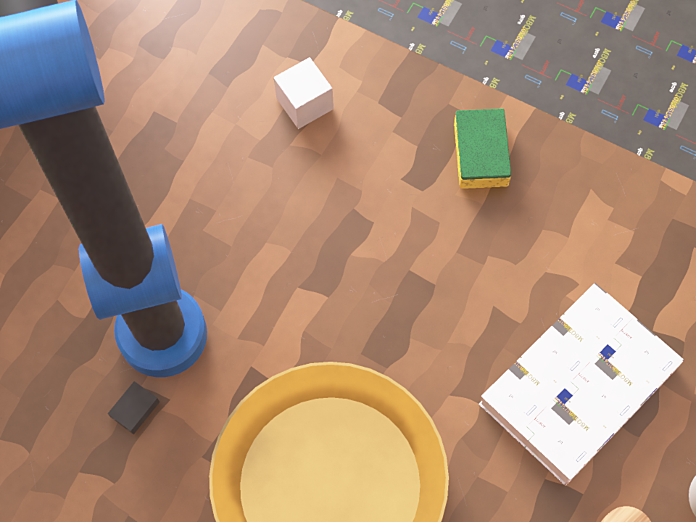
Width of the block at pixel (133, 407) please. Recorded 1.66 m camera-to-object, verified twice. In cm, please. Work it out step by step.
Distance from the camera = 166.0 cm (from the question)
Endpoints: (120, 424), (147, 391)
Size in pixels = √((147 - 120)² + (424 - 391)²) = 43 px
Focal length ≈ 1190 px
True size = distance from the camera · size in pixels / focal length = 166.0 · 43 / 1190 = 6.0 cm
